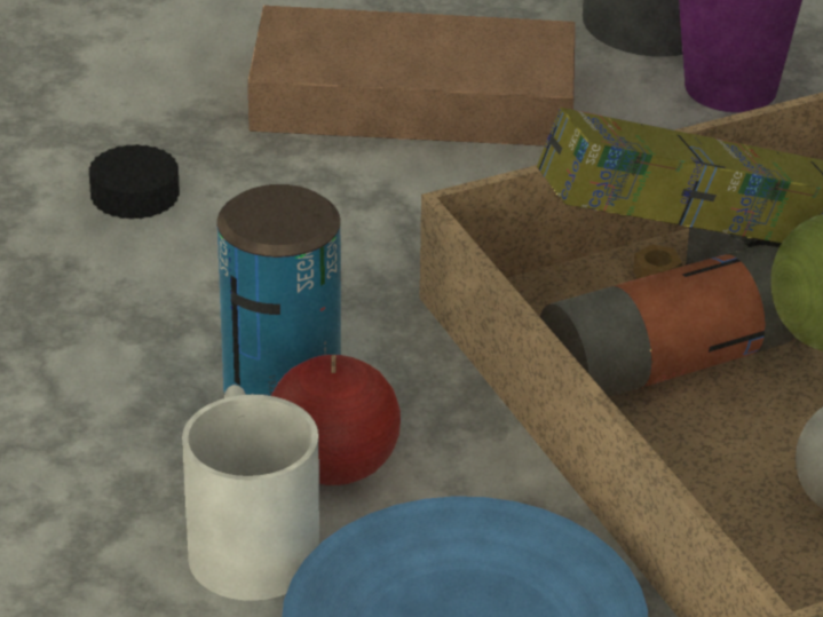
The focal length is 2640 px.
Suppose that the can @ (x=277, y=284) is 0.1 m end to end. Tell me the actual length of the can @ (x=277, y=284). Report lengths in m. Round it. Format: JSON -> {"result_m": 0.1}
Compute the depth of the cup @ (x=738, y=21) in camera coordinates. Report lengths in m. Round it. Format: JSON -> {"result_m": 1.6}
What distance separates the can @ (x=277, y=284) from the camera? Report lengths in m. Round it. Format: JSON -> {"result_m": 1.3}
